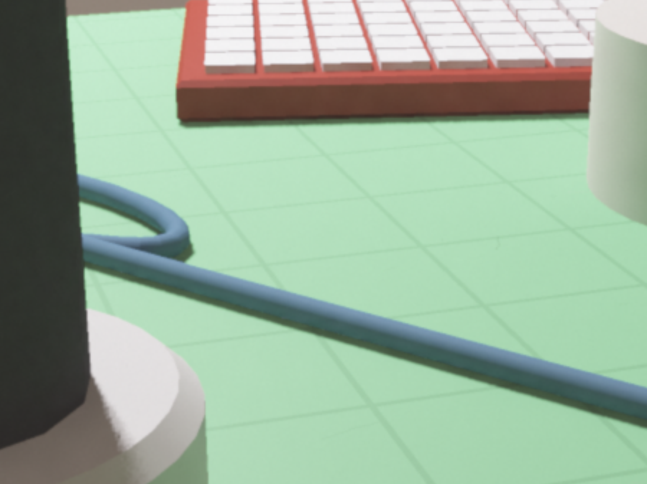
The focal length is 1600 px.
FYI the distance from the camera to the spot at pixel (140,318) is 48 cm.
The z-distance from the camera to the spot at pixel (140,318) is 48 cm.
